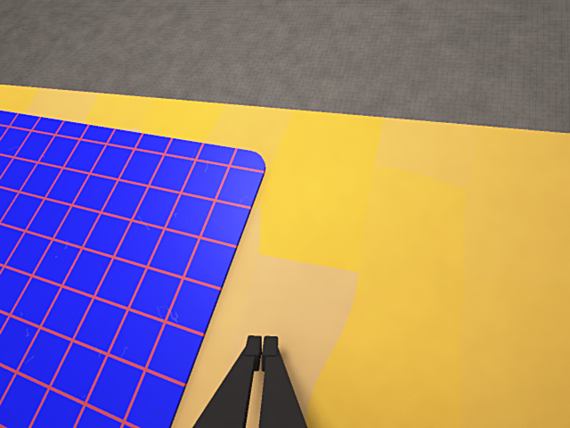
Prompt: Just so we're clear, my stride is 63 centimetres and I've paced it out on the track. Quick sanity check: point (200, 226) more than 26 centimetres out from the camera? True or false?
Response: False

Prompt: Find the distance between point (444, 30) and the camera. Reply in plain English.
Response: Its depth is about 111 centimetres.

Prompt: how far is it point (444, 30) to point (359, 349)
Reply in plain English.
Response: 123 centimetres

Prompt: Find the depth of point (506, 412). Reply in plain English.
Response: Approximately 15 centimetres.

